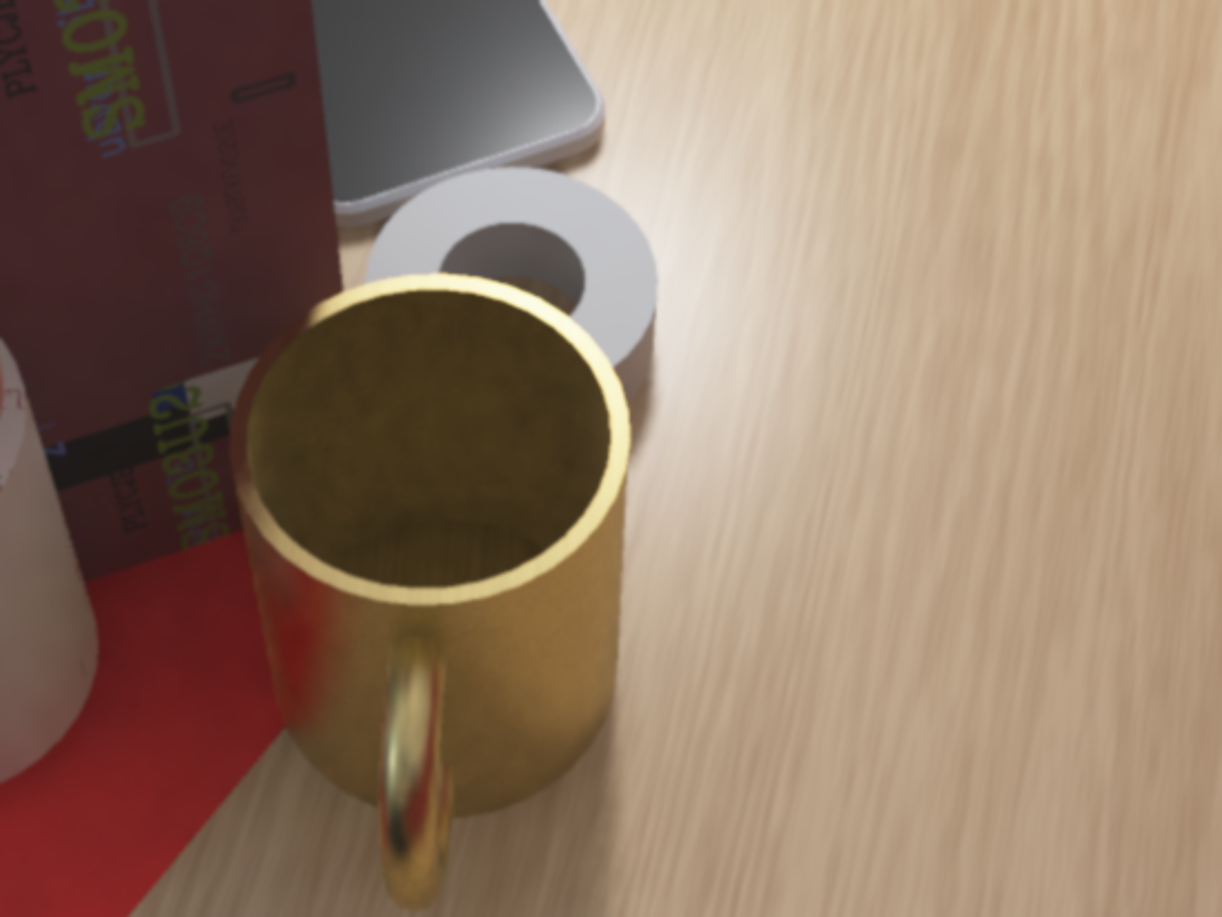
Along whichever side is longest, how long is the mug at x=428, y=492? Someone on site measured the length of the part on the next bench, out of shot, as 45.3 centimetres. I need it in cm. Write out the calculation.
Depth ≈ 46.7 cm
Edge pixels: (398, 280), (500, 809)
Size in the image = √((500 - 398)² + (809 - 280)²) = 539 px
Focal length ≈ 2470 px
Physical size = depth × size in the image / focal length = 46.7 × 539 / 2470 = 10.2 cm
